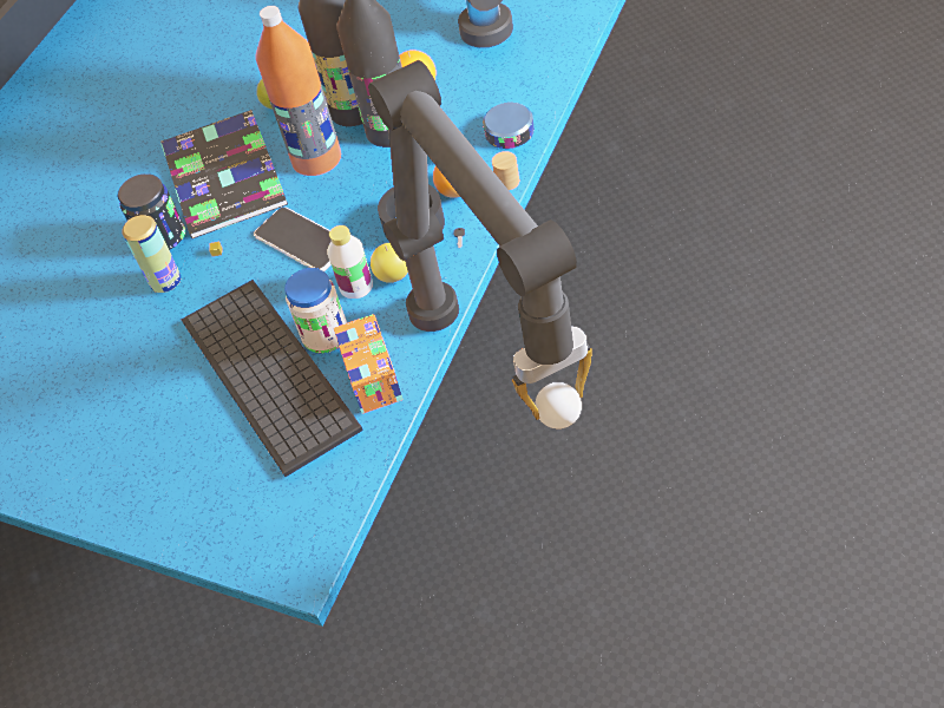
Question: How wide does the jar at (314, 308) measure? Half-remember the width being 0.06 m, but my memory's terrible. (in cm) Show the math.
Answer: Depth ≈ 185.9 cm
Opposite edges: (294, 319), (339, 301)
Size in pixels = √((339 - 294)² + (319 - 301)²) = 48 px
Focal length ≈ 1270 px
Actual size = depth × size in pixels / focal length = 185.9 × 48 / 1270 = 7.0 cm
